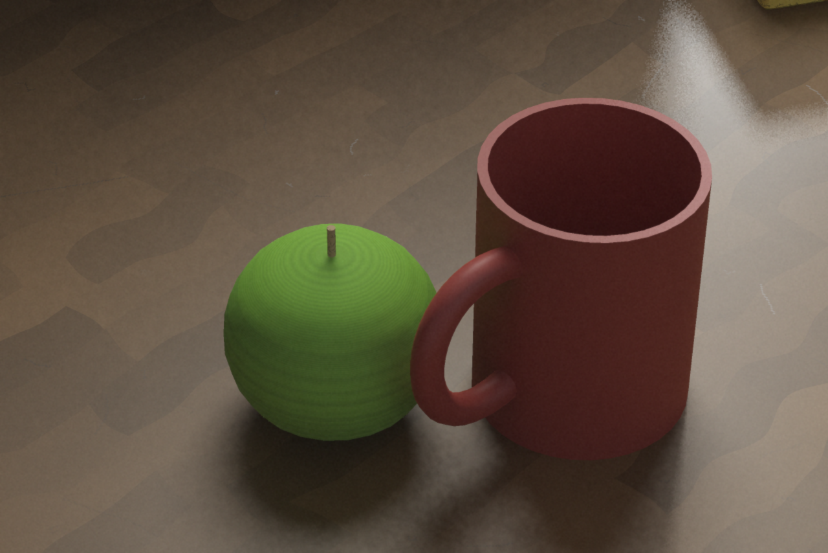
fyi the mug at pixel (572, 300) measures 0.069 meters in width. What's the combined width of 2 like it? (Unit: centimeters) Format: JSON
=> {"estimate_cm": 13.8}
